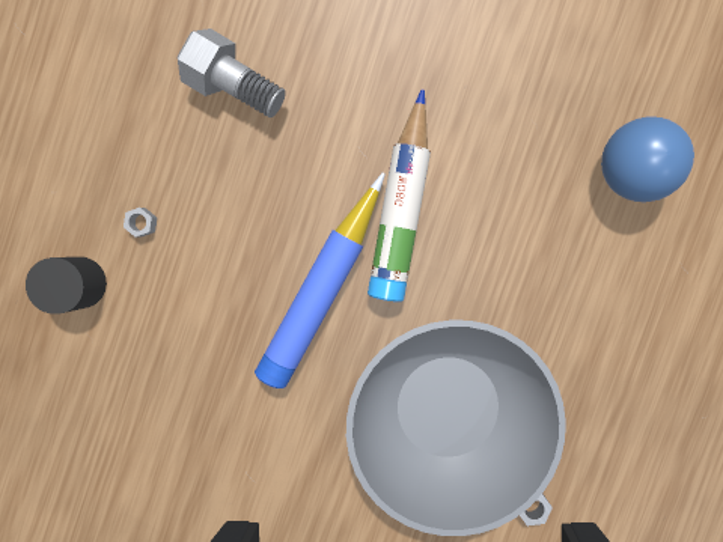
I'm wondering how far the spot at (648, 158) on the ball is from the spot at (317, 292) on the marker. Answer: 16.2 centimeters
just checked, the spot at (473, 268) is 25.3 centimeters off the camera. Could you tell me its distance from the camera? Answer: 25.3 centimeters
